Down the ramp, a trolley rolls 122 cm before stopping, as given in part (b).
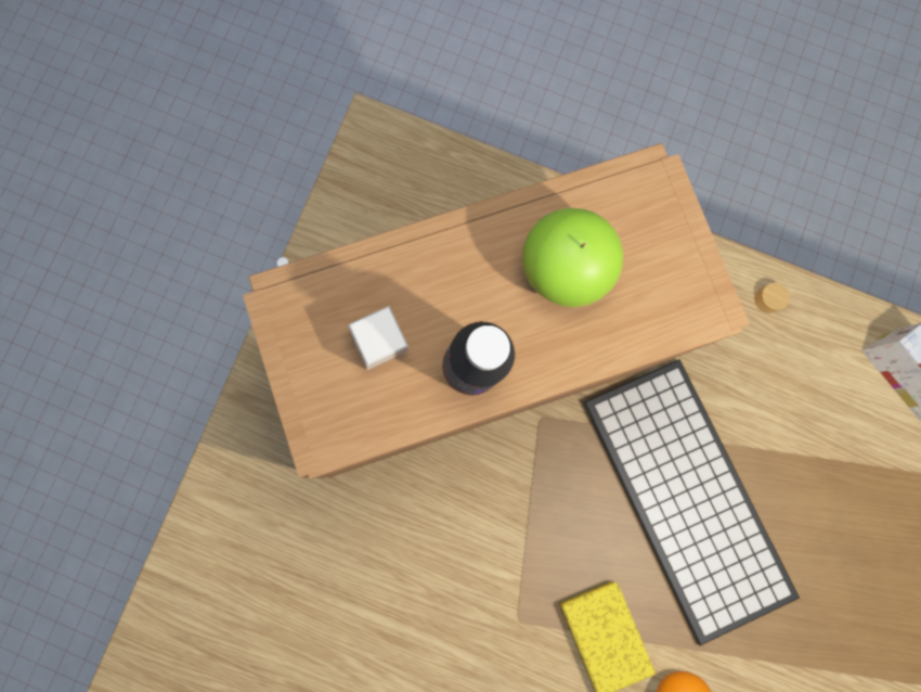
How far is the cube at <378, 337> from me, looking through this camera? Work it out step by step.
True size ≈ 3.8 cm
Opposite edges: (357, 347), (399, 328)
Size in the image = sqrt((399 - 357)^2 + (347 - 328)^2) = 46 px
Focal length ≈ 970 px
Distance = focal length * true size / size in the image = 970 * 3.8 / 46 = 80.1 cm
